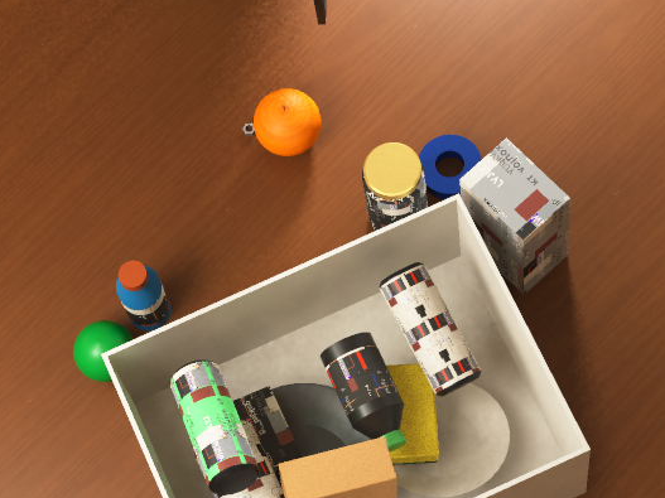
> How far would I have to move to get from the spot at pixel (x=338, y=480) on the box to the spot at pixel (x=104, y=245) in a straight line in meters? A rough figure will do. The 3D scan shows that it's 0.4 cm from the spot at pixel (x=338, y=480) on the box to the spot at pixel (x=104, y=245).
I think there's been a mix-up: it looks like 0.4 metres, not 0.4 cm.
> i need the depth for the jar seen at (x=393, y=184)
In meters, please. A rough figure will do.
2.3 metres.
